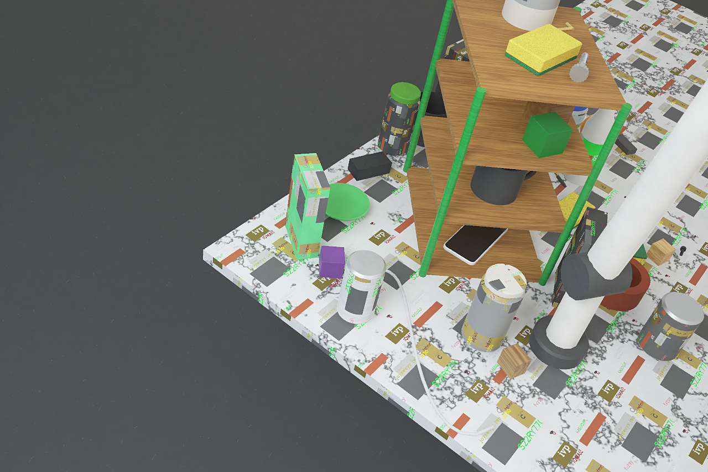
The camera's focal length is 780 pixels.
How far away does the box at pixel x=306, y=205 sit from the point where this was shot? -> 1.34 m
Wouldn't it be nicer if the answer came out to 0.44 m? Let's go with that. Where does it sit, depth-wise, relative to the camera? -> 1.34 m
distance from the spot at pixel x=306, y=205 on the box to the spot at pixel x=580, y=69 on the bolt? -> 0.49 m
